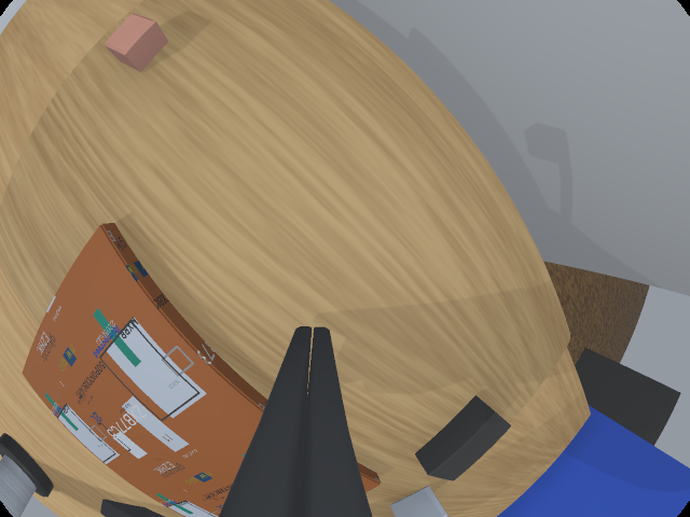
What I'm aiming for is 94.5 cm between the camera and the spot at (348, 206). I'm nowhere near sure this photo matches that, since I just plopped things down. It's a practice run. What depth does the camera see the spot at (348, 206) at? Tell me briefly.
It's 10.6 cm away.
